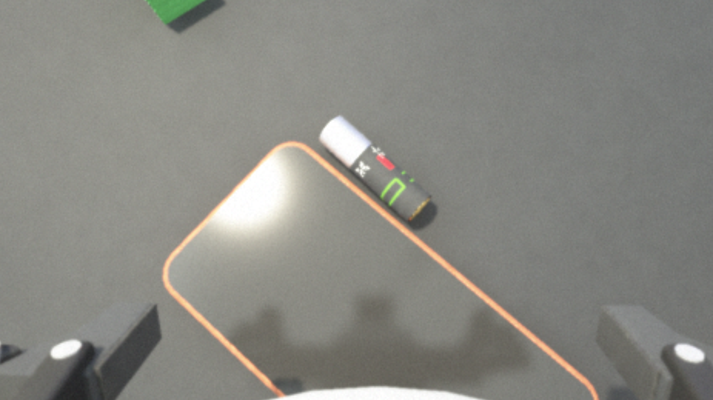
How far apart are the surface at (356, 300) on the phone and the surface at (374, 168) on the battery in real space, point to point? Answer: Roughly 5.2 cm
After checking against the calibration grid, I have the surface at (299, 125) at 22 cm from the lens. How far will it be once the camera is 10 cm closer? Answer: 12 cm
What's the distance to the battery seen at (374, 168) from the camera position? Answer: Roughly 19.7 cm
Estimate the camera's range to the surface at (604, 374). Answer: Roughly 18.9 cm
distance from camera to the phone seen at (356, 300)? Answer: Roughly 19.1 cm
